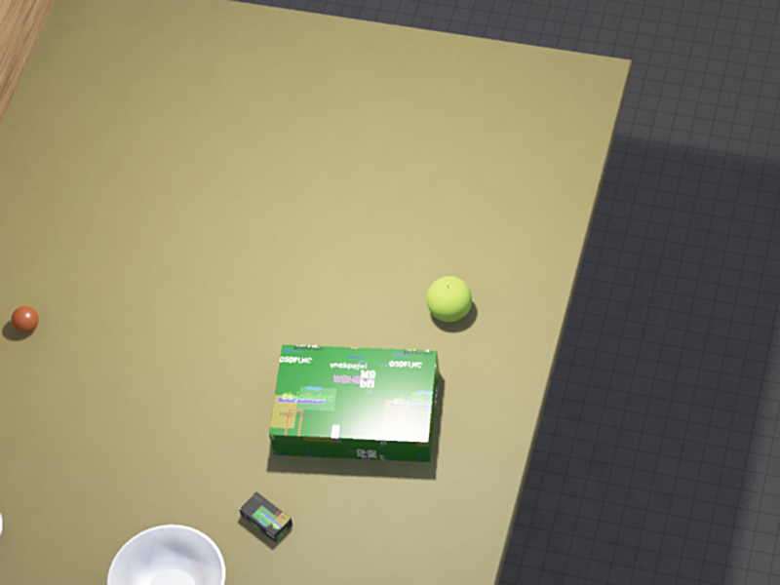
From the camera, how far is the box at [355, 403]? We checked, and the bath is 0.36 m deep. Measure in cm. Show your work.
Real span ~ 23.7 cm
Edge pixels: (274, 399), (435, 406)
Span in the image = sqrt((435 - 274)**2 + (406 - 399)**2) = 161 px
Focal length ~ 2160 px
Depth = focal length * real span / span in the image = 2160 * 23.7 / 161 = 318.0 cm
